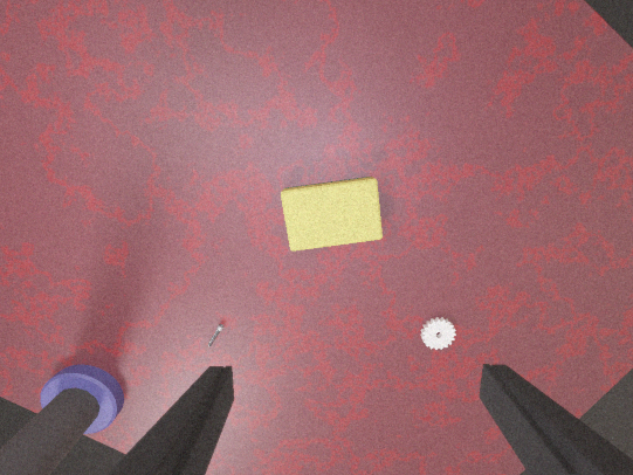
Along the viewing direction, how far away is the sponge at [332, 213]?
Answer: About 37 centimeters
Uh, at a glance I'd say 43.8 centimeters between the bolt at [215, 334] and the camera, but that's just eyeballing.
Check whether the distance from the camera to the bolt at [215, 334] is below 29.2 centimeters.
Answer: Nope
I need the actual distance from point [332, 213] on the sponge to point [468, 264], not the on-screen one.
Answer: About 17.6 centimeters
